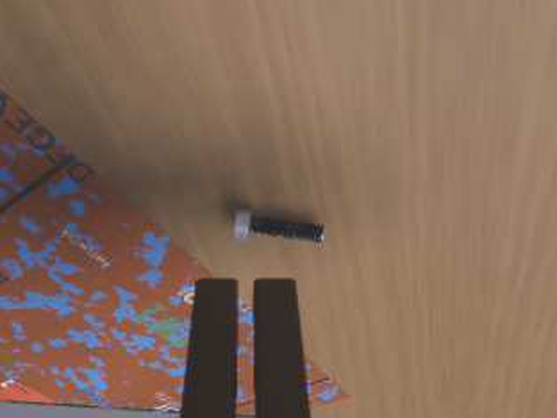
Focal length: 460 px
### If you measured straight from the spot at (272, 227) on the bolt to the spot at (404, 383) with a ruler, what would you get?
Around 117mm.

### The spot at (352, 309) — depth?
Around 172mm.

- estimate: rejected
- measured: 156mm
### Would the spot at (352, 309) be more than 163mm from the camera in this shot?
No.

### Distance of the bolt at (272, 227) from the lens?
Around 122mm.

